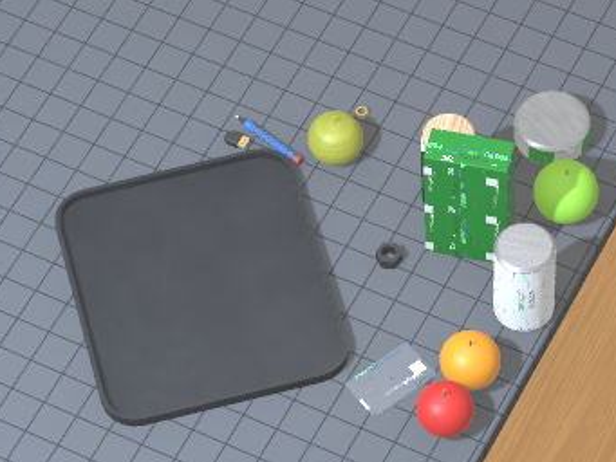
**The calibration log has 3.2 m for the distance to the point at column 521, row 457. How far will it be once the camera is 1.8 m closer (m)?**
1.4 m.

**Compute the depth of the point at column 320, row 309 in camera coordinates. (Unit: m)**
2.61 m.

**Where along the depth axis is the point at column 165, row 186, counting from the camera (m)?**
2.69 m.

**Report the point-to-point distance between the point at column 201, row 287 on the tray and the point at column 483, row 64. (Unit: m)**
0.32 m.

